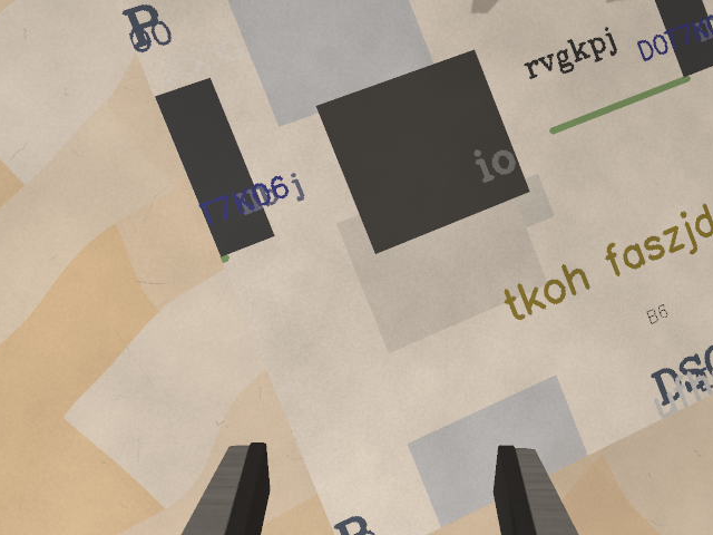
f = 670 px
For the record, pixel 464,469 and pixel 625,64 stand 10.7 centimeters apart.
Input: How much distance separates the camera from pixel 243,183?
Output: 15.2 centimeters
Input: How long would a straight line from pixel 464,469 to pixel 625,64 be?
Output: 10.7 centimeters
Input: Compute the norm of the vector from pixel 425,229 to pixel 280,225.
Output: 3.3 centimeters
